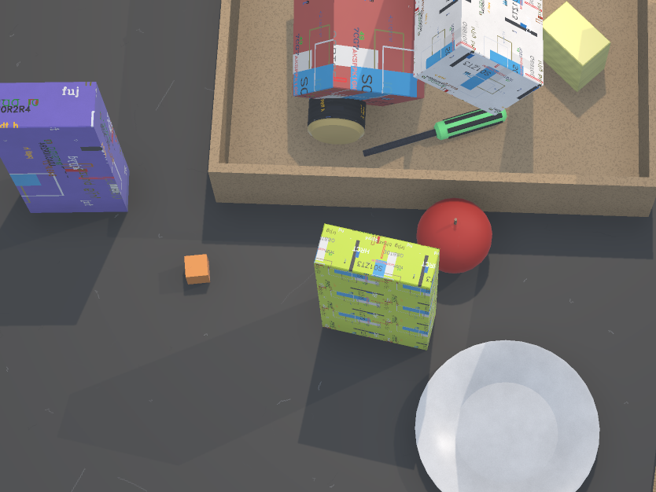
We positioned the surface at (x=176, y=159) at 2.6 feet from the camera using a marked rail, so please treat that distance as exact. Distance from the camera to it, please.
2.6 feet
